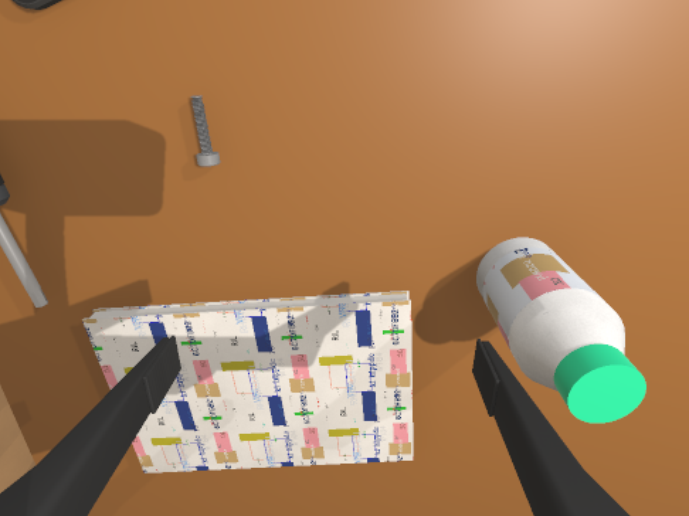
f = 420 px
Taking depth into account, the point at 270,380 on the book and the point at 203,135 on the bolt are 158mm apart.
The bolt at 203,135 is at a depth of 218mm.
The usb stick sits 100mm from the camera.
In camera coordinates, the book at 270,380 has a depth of 280mm.
